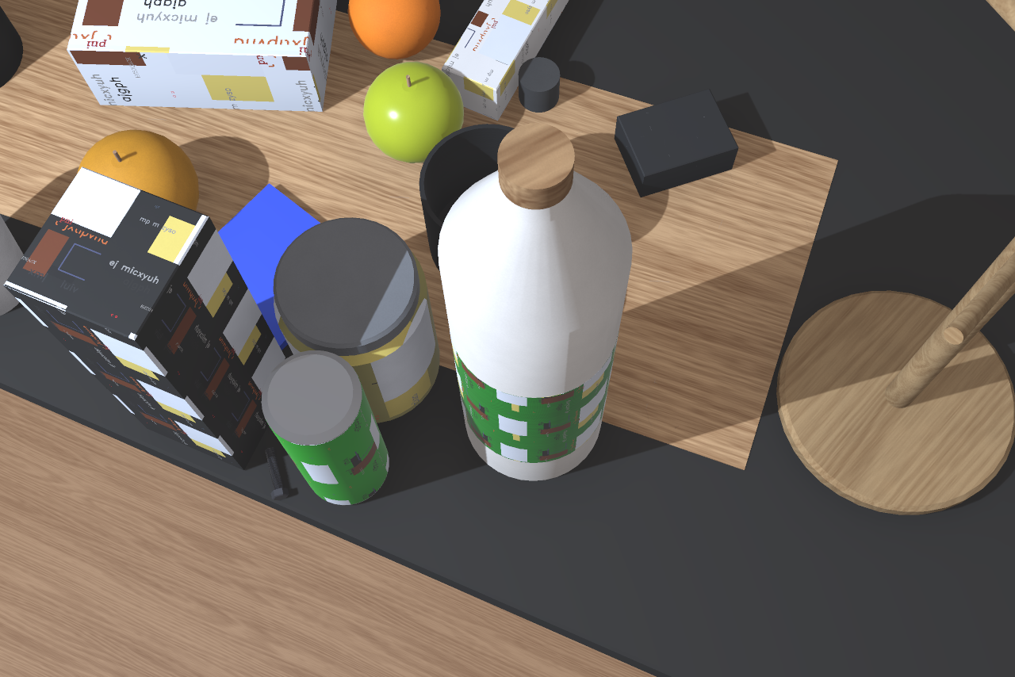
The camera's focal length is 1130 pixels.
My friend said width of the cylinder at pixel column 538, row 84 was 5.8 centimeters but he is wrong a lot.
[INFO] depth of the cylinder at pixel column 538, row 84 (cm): 79.1
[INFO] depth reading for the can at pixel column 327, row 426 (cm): 58.3
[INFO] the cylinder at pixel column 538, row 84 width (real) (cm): 2.8
